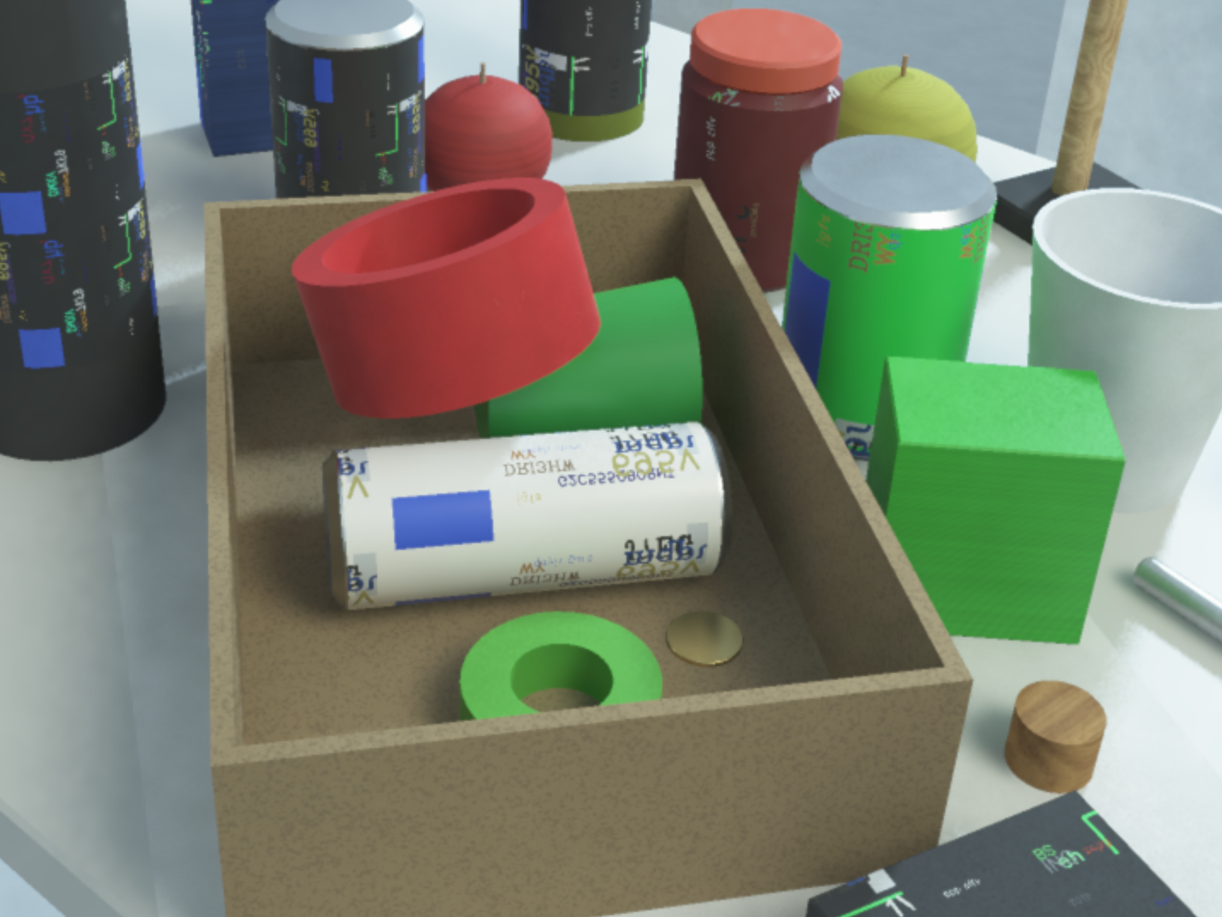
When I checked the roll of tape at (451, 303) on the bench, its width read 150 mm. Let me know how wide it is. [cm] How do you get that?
Physical span = 15.0 cm (your figure)
No estimate is needed, so the answer is 15.0 cm.
